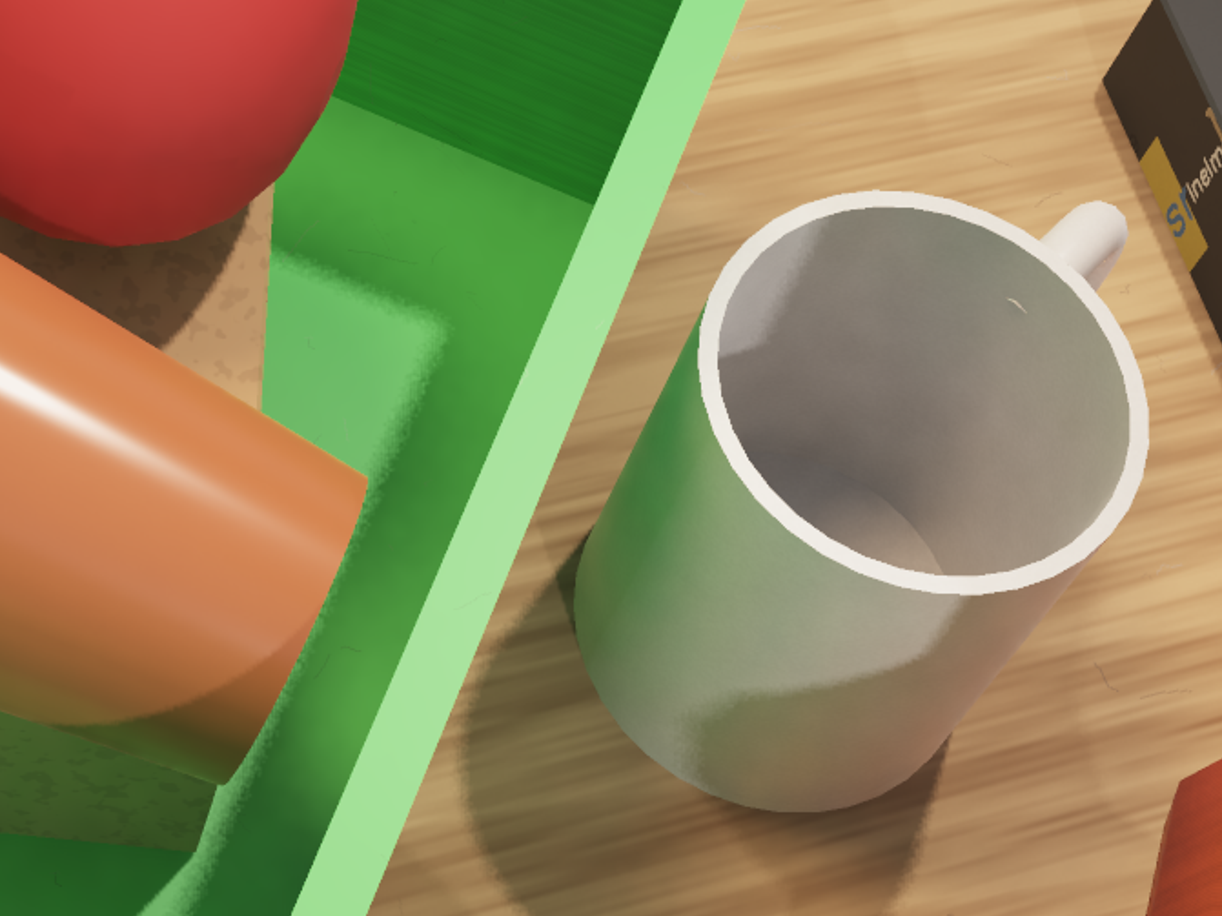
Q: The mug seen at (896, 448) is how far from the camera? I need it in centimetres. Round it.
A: 56 centimeters.
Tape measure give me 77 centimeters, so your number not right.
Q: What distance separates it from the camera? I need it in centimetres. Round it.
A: 77 centimeters.
